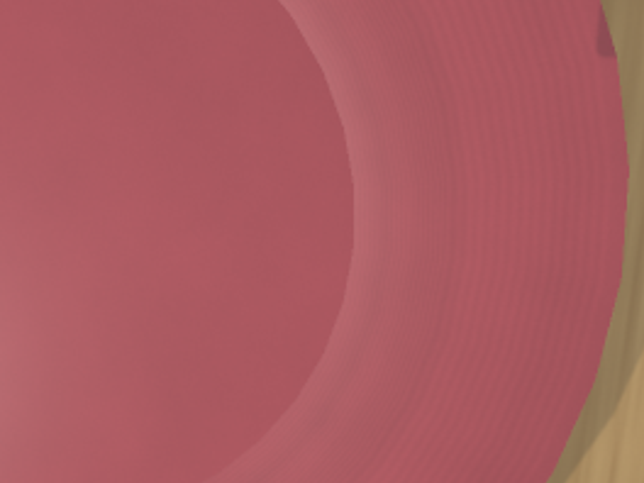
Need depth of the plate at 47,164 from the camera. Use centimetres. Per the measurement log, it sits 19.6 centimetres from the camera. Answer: The stated value is 19.6 centimetres.
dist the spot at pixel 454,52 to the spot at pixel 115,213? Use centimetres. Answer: Straight line: 8.6 centimetres.
